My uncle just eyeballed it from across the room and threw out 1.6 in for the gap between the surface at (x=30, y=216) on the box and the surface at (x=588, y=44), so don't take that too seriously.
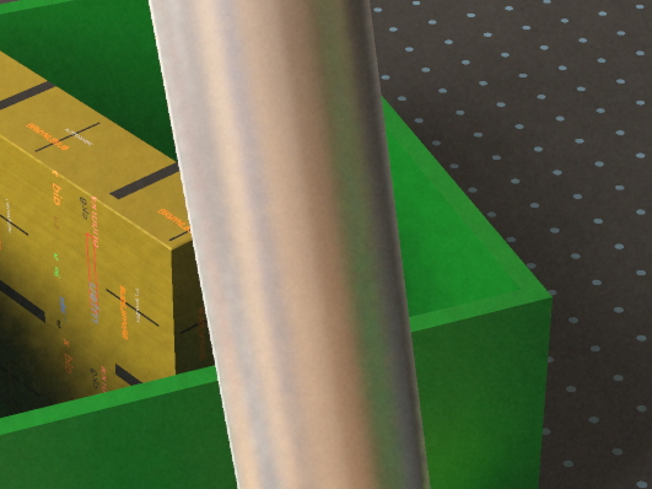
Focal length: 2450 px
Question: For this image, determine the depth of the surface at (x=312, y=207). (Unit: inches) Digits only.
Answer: 35.2

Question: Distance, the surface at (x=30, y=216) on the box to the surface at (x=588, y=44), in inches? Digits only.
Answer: 23.8

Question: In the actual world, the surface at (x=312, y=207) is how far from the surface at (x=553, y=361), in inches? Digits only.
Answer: 24.3

